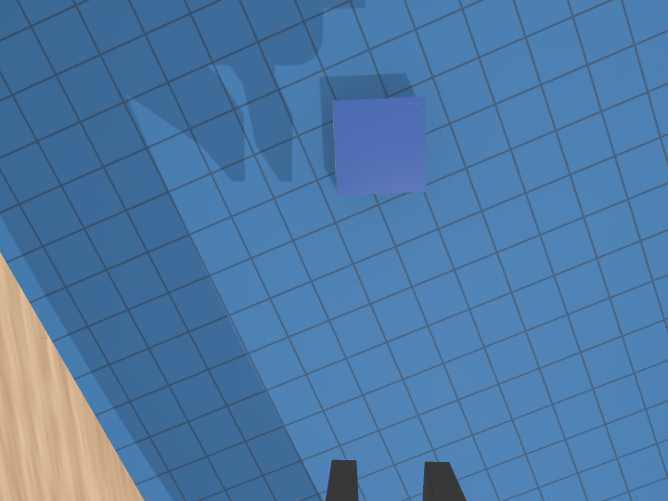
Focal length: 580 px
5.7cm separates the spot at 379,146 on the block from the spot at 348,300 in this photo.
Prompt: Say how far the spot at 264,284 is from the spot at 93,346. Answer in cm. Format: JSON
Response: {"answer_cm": 6.5}

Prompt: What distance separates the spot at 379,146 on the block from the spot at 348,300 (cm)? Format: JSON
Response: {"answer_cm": 5.7}

